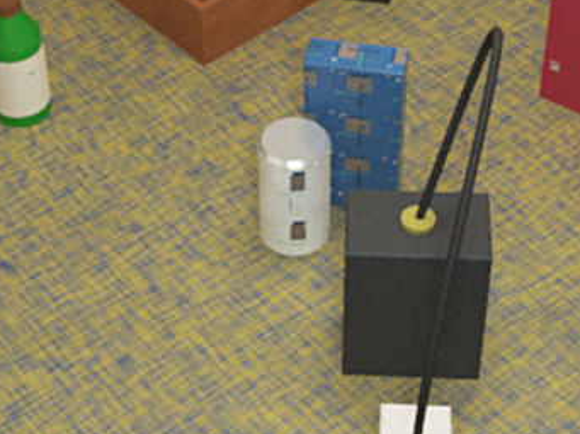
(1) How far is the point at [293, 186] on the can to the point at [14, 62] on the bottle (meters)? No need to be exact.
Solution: 0.3 m
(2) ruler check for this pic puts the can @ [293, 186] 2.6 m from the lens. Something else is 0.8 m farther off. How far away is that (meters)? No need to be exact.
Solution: 3.4 m
